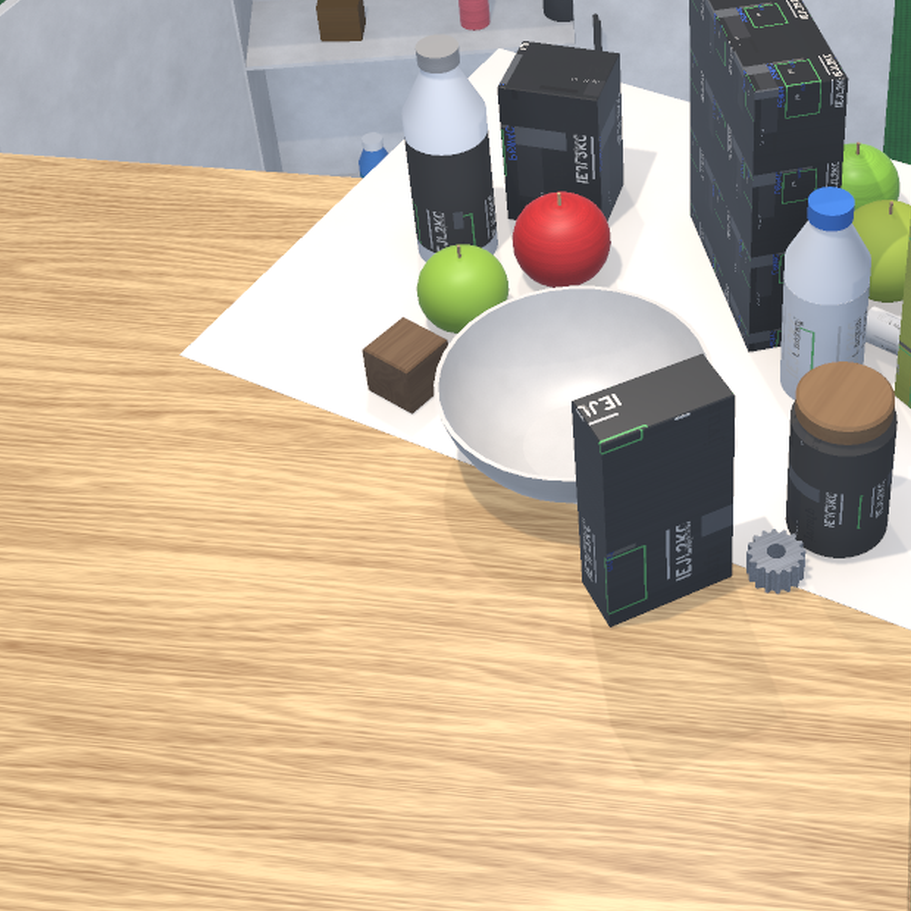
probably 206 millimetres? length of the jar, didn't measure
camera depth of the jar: 1074 millimetres
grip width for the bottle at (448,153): 59 millimetres
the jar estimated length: 126 millimetres
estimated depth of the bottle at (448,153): 1284 millimetres
